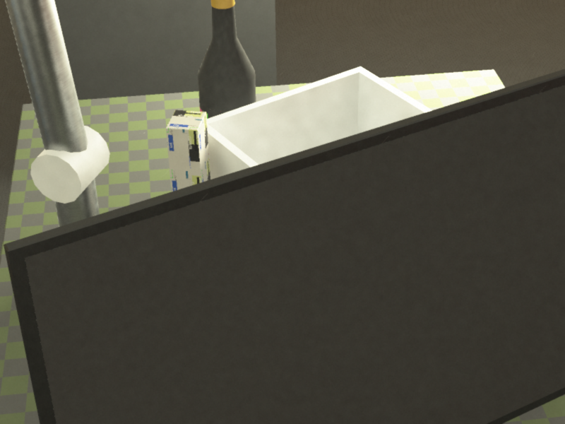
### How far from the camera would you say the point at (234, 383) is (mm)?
About 784 mm from the camera.

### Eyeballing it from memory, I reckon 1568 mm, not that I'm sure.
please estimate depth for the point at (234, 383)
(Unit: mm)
That's 784 mm.

